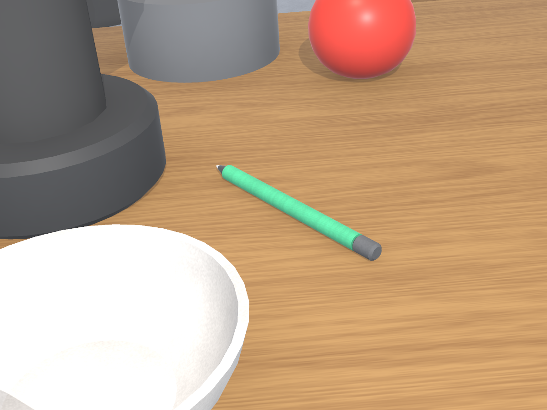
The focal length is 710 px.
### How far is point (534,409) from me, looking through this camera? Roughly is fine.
The depth of point (534,409) is 20 centimetres.

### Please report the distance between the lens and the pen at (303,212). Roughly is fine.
The range from the camera to the pen at (303,212) is 28 centimetres.

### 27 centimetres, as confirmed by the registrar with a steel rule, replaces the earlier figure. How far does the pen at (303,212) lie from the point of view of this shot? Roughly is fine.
The range from the camera to the pen at (303,212) is 27 centimetres.

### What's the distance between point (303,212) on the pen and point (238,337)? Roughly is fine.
In the real scene, point (303,212) on the pen and point (238,337) are separated by 10 centimetres, point to point.

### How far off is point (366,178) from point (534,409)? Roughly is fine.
The vector from point (534,409) to point (366,178) has a length of 13 centimetres.

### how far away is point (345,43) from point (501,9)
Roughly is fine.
Measured point to point, point (501,9) and point (345,43) are 18 centimetres apart.

